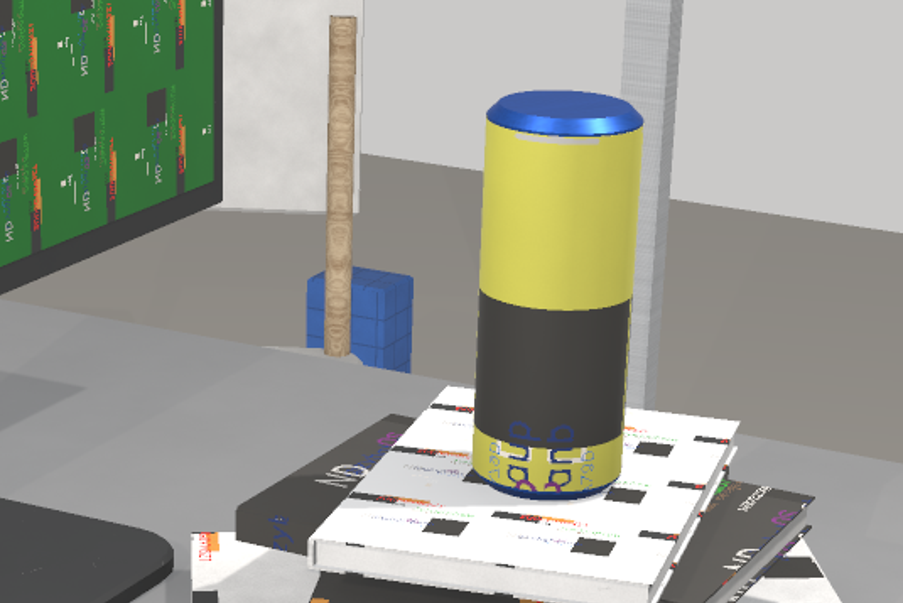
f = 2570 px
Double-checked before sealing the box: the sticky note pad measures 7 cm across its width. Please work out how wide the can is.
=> Something like 5.2 cm.
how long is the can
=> Probably 13.8 cm.
